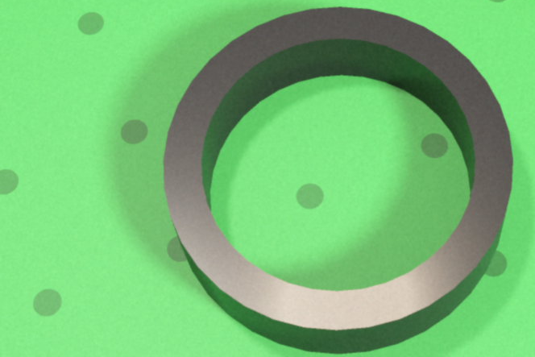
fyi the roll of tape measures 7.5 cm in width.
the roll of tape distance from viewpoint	32.6 cm
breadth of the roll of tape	7.5 cm
